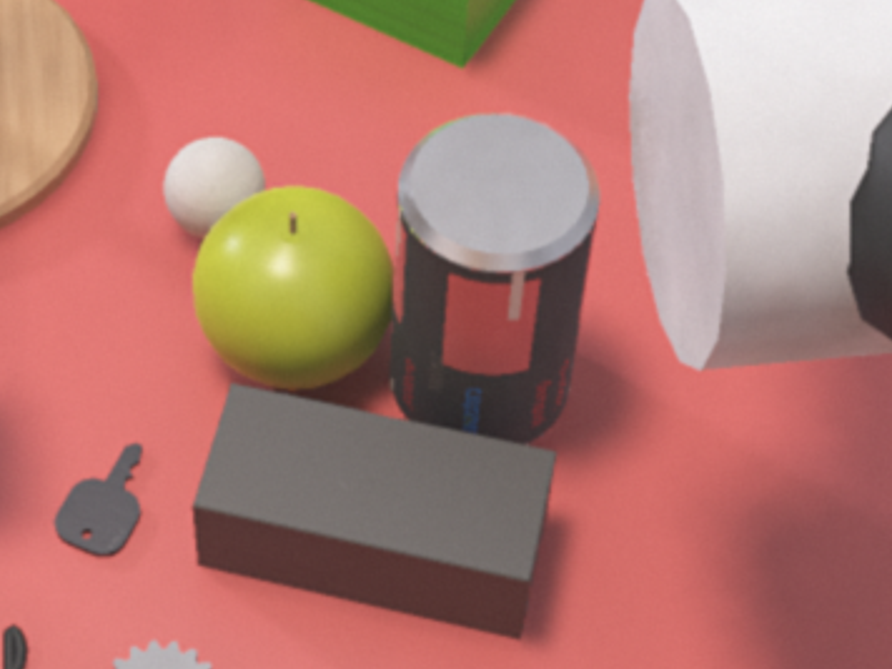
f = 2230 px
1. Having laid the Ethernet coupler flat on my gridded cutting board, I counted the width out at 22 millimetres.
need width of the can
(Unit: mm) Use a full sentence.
The true width of the can is 63 millimetres.
